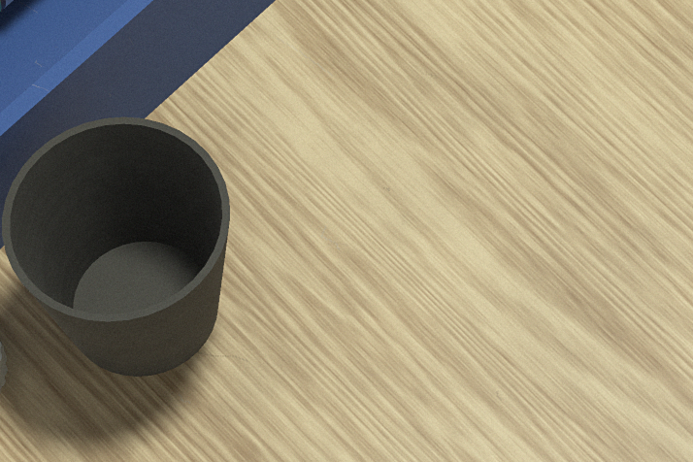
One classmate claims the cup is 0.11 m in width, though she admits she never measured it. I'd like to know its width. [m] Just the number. 0.09
